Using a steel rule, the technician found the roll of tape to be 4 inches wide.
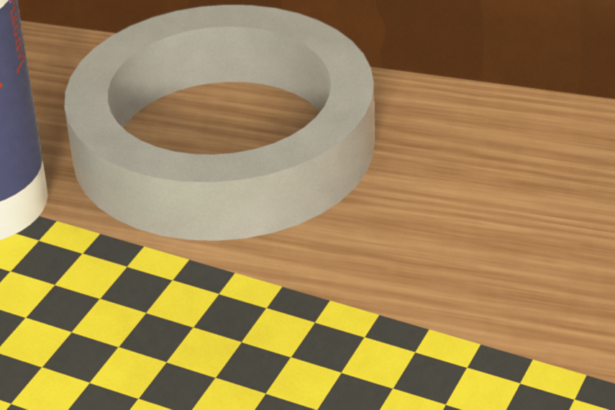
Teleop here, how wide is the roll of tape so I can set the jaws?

According to the information above, 4 inches.

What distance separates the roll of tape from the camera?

That's 22 inches.

